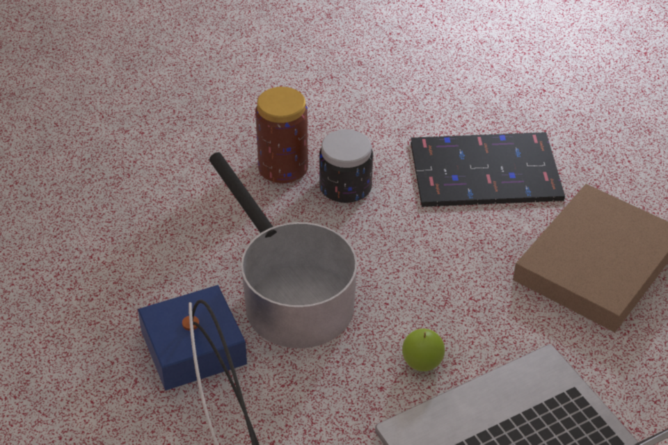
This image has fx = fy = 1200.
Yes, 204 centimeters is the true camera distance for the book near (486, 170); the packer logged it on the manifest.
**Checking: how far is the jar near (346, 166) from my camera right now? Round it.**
About 194 centimeters.

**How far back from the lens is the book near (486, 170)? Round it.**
204 centimeters.

